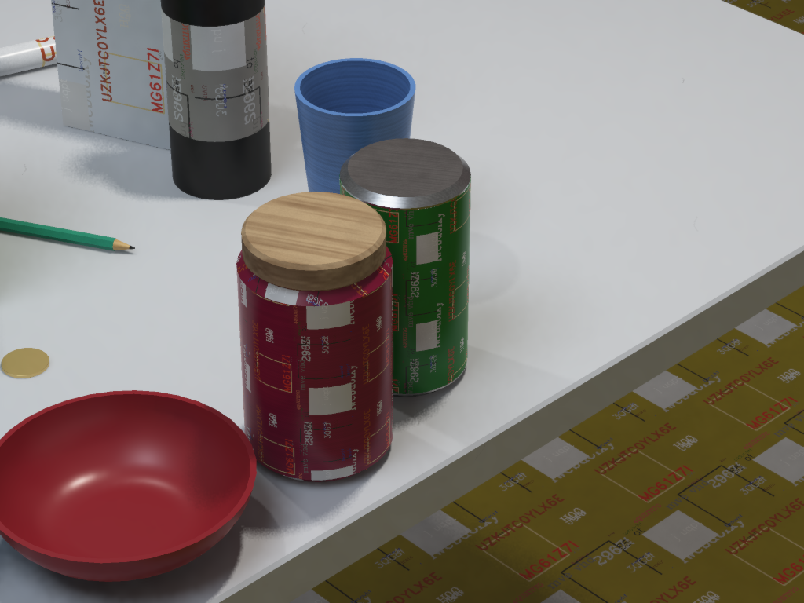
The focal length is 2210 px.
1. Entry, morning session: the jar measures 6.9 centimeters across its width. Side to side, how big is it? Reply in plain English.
It's 6.9 centimeters, as stated.
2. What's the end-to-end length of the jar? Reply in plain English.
13.5 centimeters end to end.
